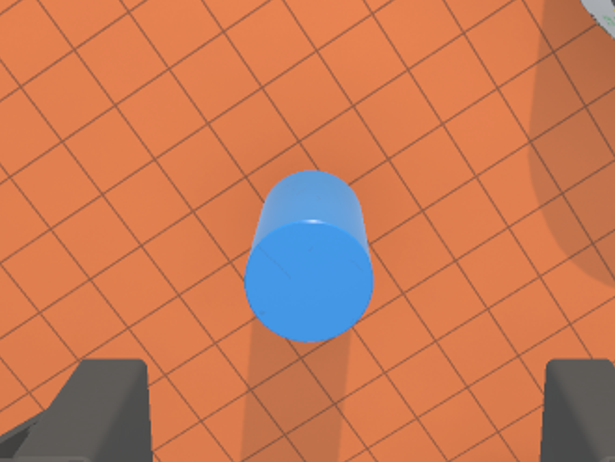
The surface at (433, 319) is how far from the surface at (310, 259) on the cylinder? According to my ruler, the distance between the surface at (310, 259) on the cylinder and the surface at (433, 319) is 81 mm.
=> 81 mm.
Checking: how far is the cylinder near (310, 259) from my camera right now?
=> 201 mm.
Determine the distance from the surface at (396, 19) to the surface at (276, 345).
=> 110 mm.
